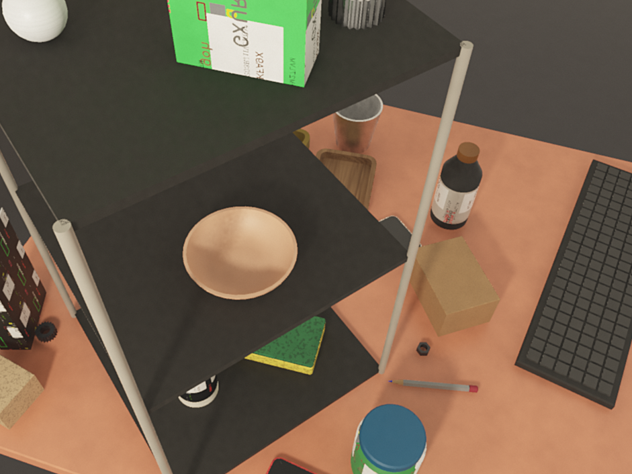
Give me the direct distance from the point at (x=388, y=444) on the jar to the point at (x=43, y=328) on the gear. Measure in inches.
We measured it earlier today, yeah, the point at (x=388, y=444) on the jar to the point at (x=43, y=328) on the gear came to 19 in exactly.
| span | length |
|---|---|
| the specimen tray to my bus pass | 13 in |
19

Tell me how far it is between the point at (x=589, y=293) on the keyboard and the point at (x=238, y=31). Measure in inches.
28

